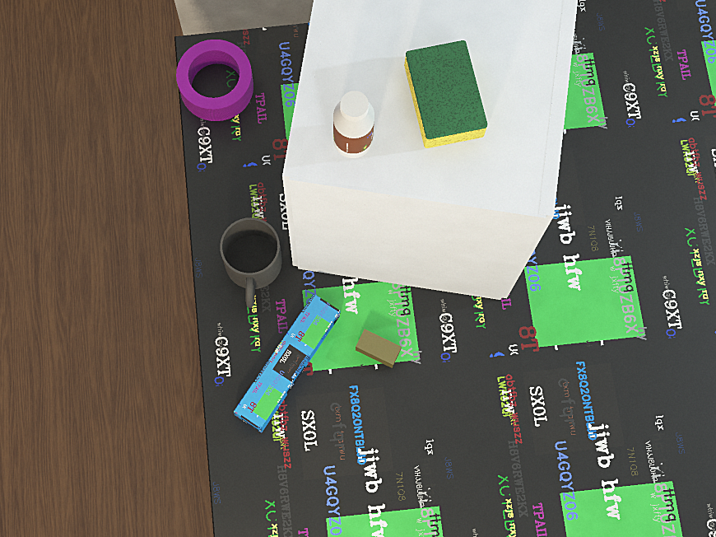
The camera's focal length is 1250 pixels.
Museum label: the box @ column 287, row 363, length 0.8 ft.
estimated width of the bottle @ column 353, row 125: 0.2 ft
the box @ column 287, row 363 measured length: 0.8 ft
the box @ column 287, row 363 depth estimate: 6.9 ft
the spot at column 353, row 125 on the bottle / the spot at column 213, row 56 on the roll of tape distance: 2.3 ft
